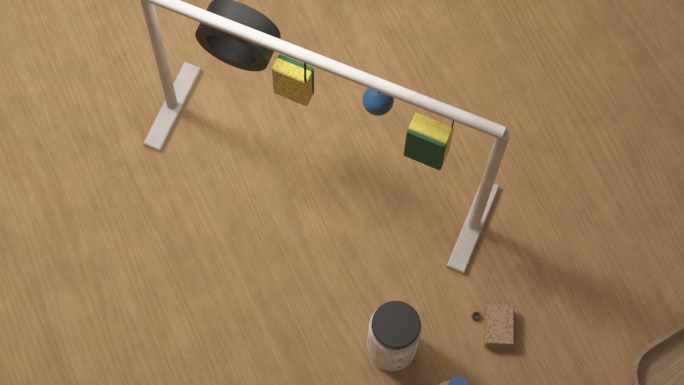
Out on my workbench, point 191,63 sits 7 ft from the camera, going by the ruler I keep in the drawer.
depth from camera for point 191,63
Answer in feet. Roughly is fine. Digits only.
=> 7
